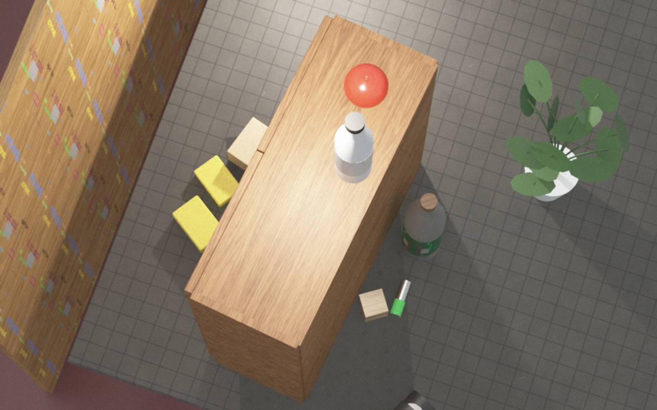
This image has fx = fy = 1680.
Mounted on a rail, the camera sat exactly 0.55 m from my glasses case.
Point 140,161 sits 3.95 m from the camera.
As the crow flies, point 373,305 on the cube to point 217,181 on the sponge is 0.39 m.
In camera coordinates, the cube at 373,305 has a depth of 3.2 m.
